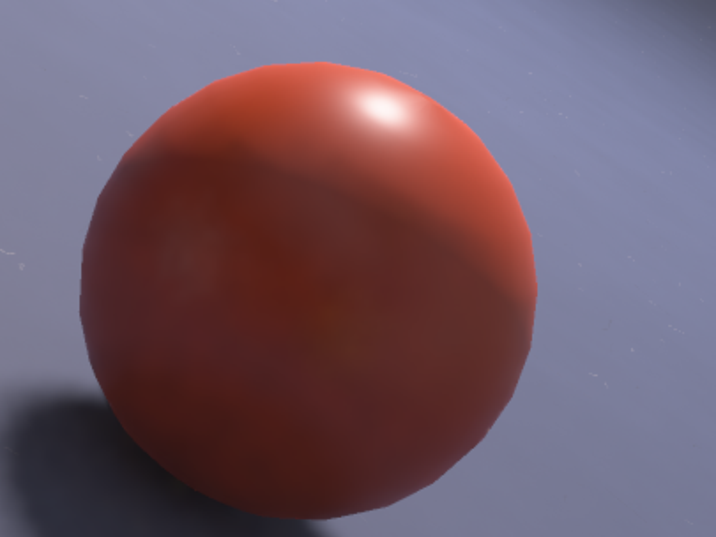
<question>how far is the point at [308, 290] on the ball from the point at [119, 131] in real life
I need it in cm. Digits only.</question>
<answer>16.7</answer>
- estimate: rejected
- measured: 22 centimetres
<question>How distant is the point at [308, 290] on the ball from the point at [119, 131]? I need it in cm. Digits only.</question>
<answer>22</answer>
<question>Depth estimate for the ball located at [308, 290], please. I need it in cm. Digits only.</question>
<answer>30.1</answer>
